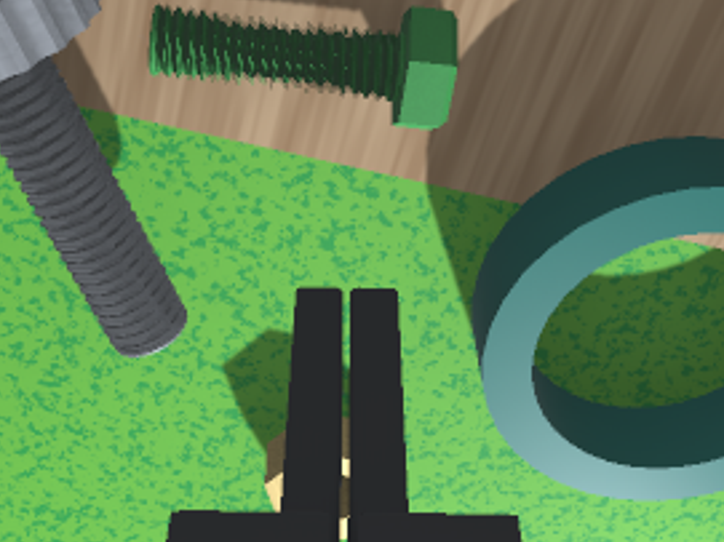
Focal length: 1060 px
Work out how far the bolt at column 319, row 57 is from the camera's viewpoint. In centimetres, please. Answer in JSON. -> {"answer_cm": 22}
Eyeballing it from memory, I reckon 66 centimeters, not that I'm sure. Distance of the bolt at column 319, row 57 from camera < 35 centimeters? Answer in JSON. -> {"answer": true}
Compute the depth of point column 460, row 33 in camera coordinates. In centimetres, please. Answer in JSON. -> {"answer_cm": 24}
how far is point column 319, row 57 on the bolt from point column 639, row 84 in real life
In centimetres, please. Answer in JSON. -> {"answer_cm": 8}
